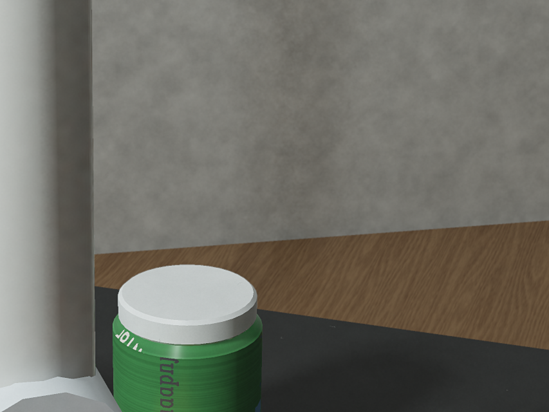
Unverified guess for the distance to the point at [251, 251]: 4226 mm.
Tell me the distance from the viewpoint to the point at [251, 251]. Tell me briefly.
Around 3579 mm.
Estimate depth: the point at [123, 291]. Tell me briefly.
About 974 mm.
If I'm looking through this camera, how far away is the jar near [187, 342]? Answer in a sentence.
The depth is 945 mm.
